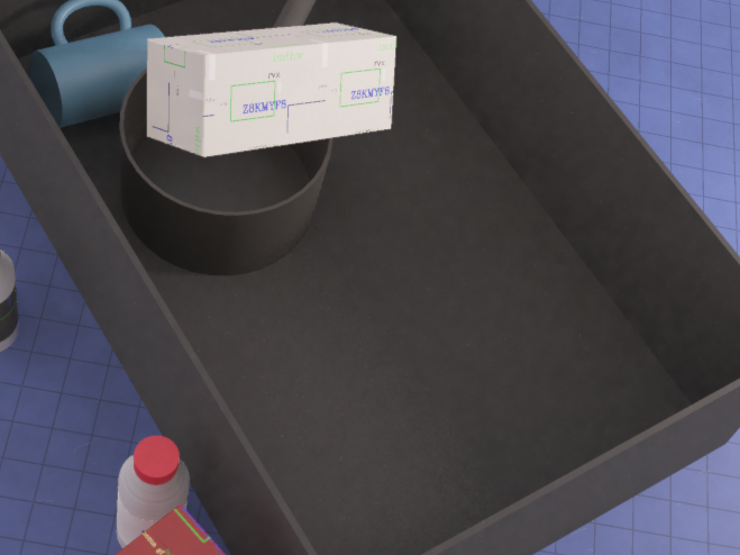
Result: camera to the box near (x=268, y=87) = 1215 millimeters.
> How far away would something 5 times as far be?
6075 millimeters
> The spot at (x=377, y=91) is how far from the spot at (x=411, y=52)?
288 millimeters
